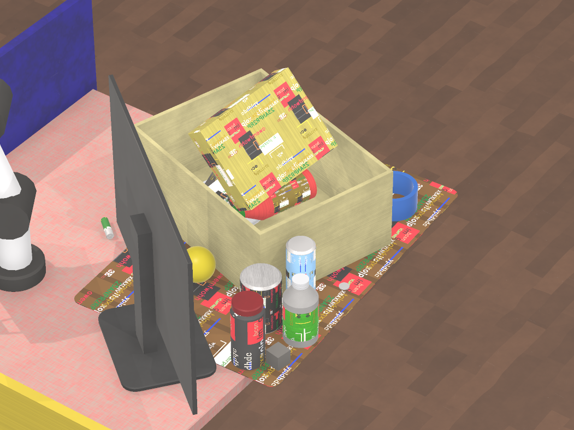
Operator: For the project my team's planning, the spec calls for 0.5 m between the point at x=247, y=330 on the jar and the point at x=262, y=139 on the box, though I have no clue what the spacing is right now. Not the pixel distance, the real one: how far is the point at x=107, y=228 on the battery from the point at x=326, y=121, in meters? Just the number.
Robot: 0.5
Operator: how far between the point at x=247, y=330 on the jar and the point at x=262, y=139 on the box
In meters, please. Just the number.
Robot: 0.4
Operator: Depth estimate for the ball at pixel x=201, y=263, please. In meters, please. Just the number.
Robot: 4.7
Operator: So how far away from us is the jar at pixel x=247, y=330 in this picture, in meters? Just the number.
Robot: 4.5
